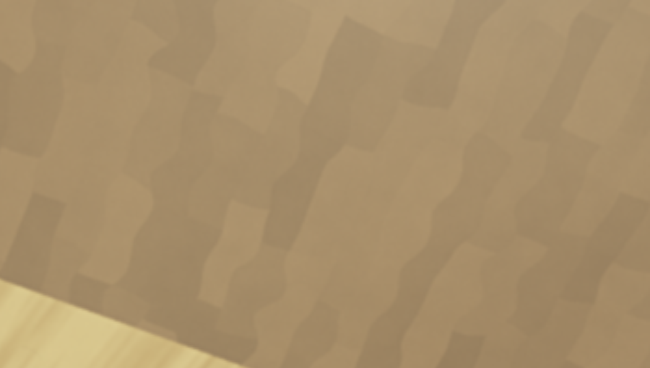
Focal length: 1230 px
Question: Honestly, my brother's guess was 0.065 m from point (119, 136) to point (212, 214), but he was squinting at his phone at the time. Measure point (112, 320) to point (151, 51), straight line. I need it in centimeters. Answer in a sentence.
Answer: My estimate is 9.2 cm.

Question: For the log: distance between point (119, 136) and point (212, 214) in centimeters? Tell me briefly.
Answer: About 3.5 cm, straight-line.

